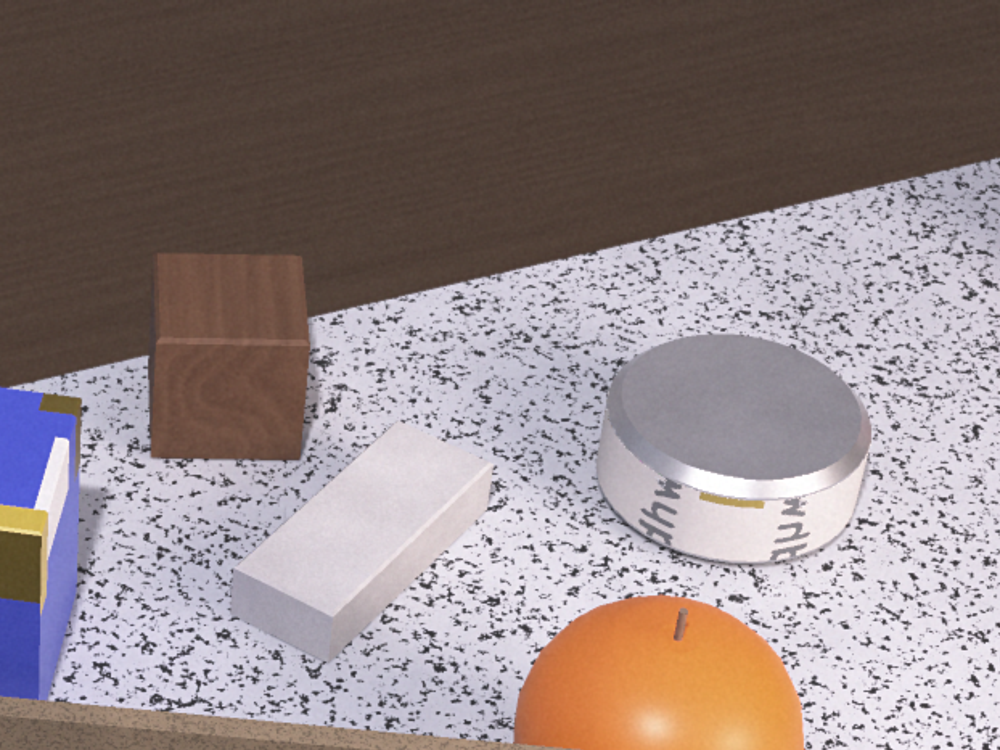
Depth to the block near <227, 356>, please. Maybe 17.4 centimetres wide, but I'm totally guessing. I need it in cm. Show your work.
Actual size ≈ 5.1 cm
Endpoints: (148, 355), (307, 358)
Size in the image = √((307 - 148)² + (358 - 355)²) = 159 px
Focal length ≈ 3010 px
Depth = focal length × actual size / size in the image = 3010 × 5.1 / 159 = 96.5 cm
